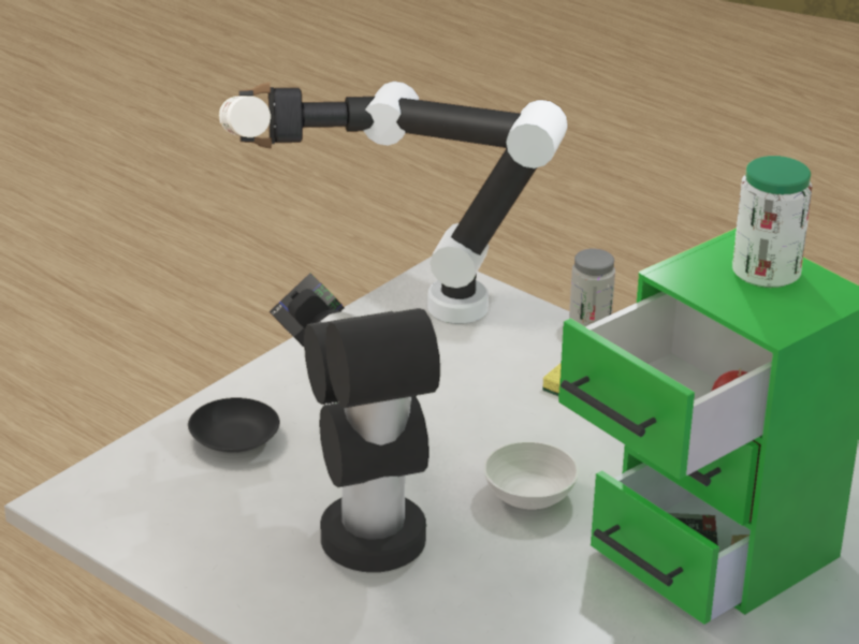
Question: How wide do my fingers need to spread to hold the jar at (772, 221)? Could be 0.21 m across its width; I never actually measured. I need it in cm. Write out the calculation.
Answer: Distance ≈ 250.8 cm
Opposite edges: (737, 217), (807, 225)
Size in pixels = √((807 - 737)² + (225 - 217)²) = 70 px
Focal length ≈ 2060 px
True size = distance × size in pixels / focal length = 250.8 × 70 / 2060 = 8.5 cm
